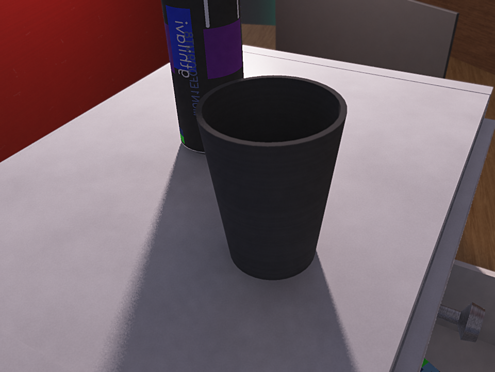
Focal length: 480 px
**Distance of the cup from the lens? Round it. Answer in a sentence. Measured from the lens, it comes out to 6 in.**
The camera is 6 in from the cup.

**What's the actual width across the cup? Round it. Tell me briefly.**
2 in

